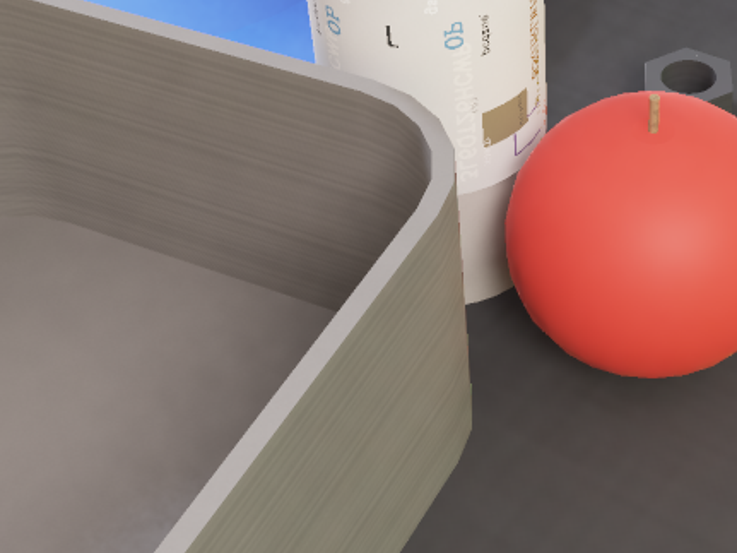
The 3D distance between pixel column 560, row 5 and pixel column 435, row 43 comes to 17 cm.
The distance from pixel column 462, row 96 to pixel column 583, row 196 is 4 cm.
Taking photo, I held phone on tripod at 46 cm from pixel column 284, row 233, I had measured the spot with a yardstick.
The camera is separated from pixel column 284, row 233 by 46 cm.
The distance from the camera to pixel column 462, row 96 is 42 cm.
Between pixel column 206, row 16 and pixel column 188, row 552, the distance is 29 cm.
